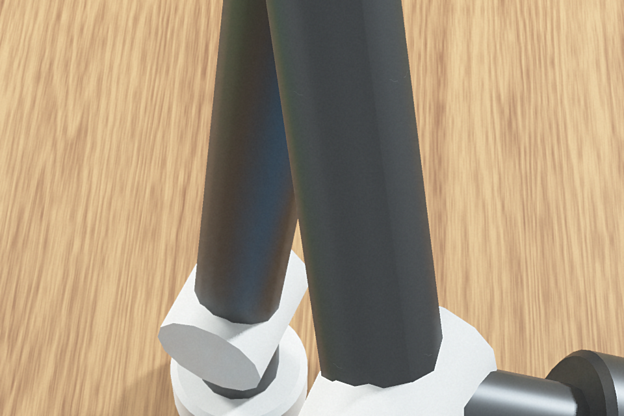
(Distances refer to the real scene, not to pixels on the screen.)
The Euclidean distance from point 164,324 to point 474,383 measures 266 mm.
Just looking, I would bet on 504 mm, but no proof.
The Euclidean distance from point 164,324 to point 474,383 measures 266 mm.
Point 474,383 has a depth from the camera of 521 mm.
